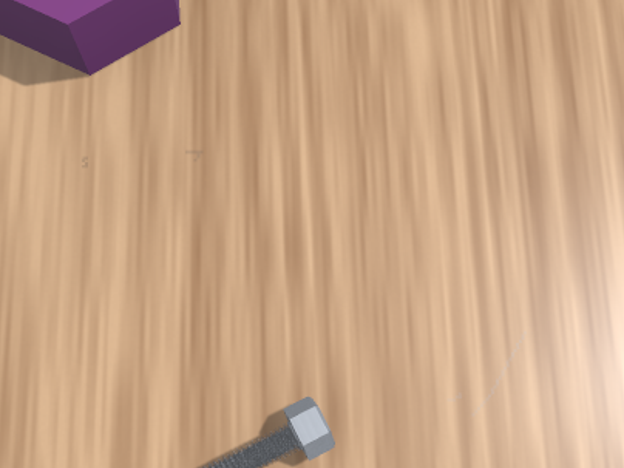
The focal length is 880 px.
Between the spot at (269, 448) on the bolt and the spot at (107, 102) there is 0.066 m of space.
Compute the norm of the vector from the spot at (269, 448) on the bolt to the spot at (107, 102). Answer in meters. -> 0.066 m
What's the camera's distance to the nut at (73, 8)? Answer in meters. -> 0.14 m
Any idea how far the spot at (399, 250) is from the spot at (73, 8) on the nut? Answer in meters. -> 0.065 m
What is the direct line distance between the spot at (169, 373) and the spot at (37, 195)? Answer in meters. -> 0.037 m
